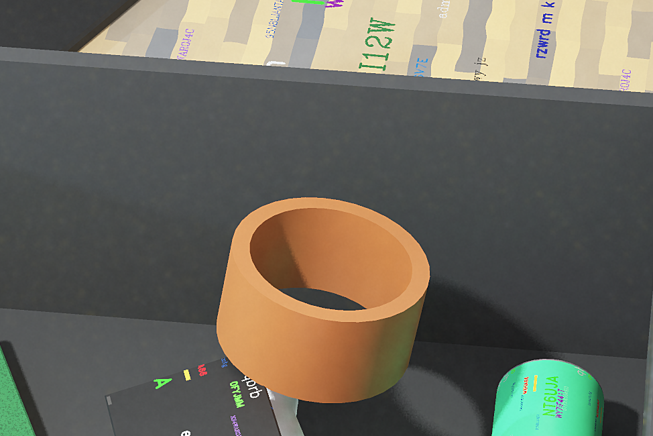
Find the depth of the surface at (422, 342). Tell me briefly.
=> Looks like 1.49 metres.
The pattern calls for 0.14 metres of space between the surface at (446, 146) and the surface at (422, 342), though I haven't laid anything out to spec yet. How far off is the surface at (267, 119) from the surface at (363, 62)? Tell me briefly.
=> It comes to 0.27 metres.
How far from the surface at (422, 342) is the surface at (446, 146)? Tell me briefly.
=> 0.13 metres or so.
